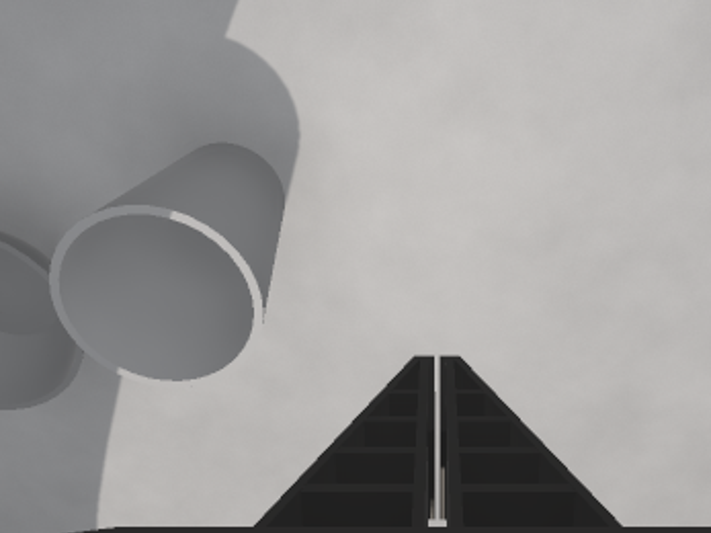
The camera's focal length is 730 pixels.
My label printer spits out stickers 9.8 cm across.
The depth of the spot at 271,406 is 37.3 cm.
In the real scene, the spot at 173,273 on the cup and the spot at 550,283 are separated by 16.2 cm, point to point.
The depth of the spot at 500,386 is 35.2 cm.
